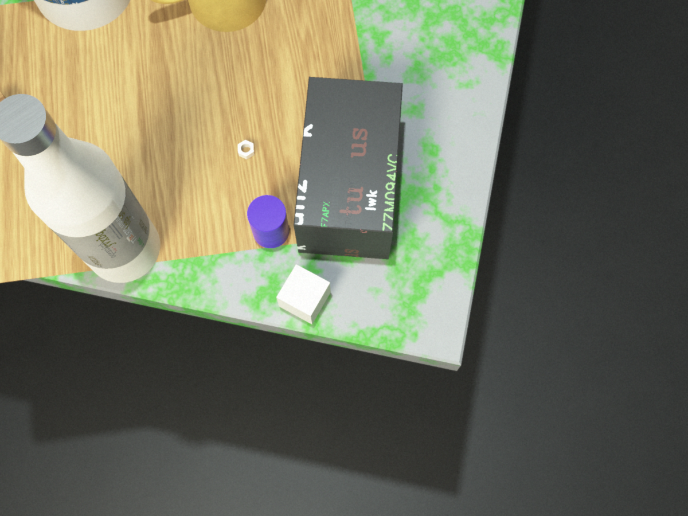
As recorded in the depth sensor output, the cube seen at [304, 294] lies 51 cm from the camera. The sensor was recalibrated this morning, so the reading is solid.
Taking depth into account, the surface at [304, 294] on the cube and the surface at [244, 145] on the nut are 11.6 cm apart.
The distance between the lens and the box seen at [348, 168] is 50.1 cm.
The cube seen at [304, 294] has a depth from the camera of 51 cm.
